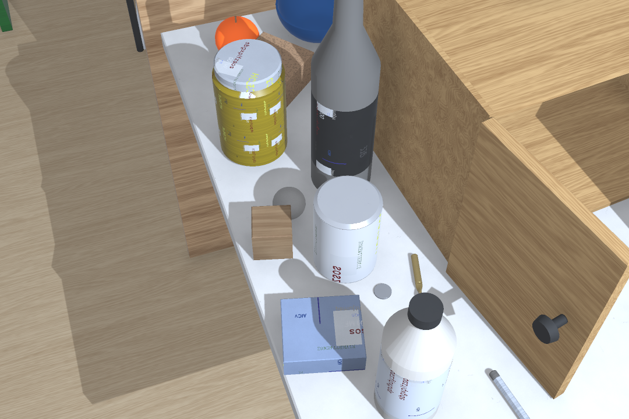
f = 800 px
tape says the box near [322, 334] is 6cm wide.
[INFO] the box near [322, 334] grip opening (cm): 6
